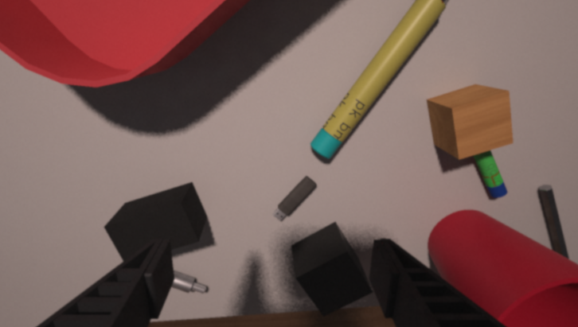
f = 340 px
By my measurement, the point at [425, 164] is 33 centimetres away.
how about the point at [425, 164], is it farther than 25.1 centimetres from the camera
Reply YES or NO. YES.
